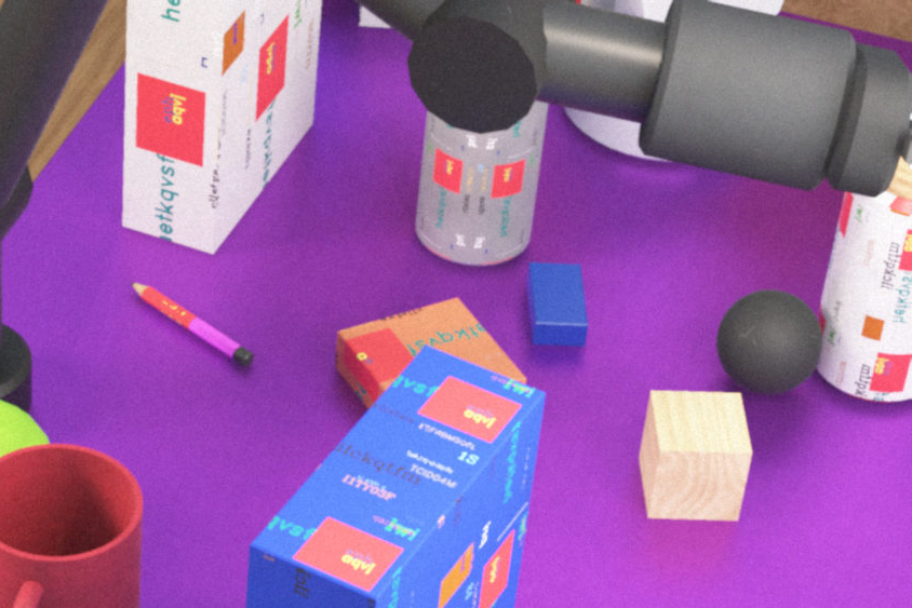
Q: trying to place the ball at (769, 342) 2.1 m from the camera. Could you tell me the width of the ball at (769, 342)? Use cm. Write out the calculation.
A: Distance ≈ 161.3 cm
Edges: (716, 342), (821, 342)
Size in the image = 821 − 716 = 105 px
Focal length ≈ 3010 px
Actual size = distance × size in the image ÷ focal length = 161.3 × 105 ÷ 3010 = 5.6 cm
